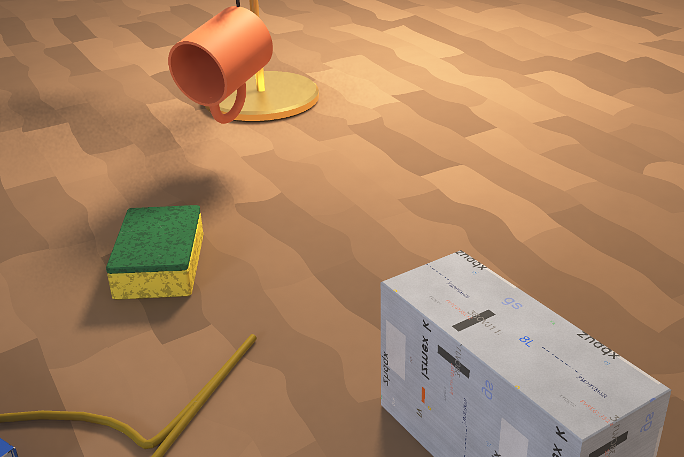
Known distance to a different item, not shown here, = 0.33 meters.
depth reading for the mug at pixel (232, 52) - 0.789 meters
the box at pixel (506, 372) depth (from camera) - 0.435 meters
